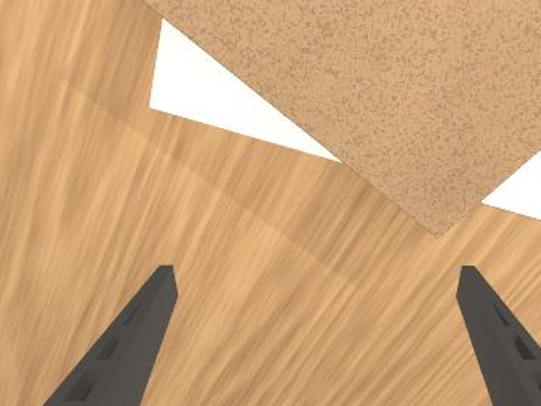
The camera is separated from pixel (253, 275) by 338 millimetres.
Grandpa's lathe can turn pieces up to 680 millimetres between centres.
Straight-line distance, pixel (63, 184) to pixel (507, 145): 274 millimetres.
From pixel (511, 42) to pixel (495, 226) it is 134 millimetres.
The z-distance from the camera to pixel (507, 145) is 238 millimetres.
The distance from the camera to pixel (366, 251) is 319 millimetres.
